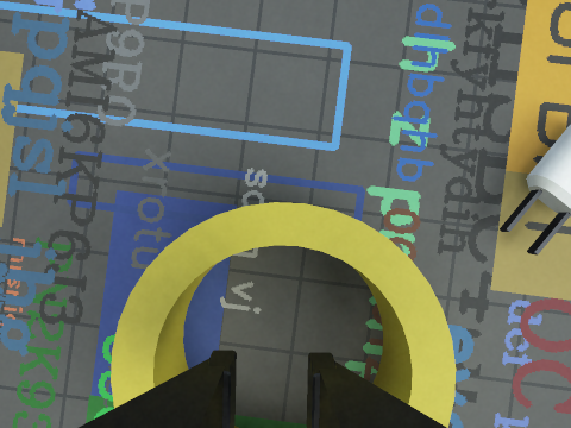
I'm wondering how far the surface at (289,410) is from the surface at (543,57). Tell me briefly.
A string stretched from the surface at (543,57) to the surface at (289,410) would measure 16.4 cm.
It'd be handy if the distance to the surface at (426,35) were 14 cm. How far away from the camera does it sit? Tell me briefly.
Measured from the camera, the surface at (426,35) is 21.1 cm away.
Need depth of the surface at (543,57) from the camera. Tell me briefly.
The range from the camera to the surface at (543,57) is 21.1 cm.
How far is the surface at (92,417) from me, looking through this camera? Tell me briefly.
The camera sees the surface at (92,417) at a depth of 21.1 cm.
